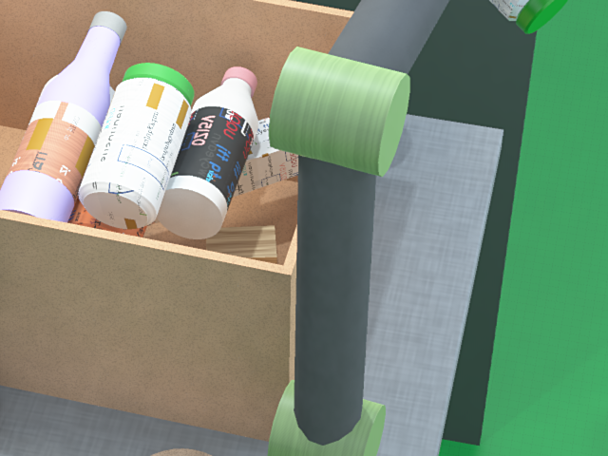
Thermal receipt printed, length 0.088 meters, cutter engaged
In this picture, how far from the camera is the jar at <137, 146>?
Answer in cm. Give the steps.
Actual size ≈ 6.4 cm
Edges: (99, 132), (175, 158)
Size in the image = √((175 − 99)² + (158 − 132)²) = 80 px
Focal length ≈ 2050 px
Depth = focal length × actual size / size in the image = 2050 × 6.4 / 80 = 164.0 cm
